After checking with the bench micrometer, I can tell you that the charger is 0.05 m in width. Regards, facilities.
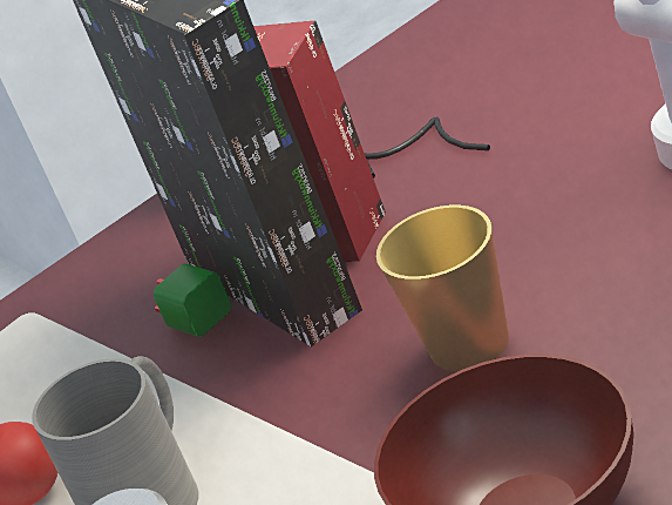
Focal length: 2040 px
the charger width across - 0.05 m
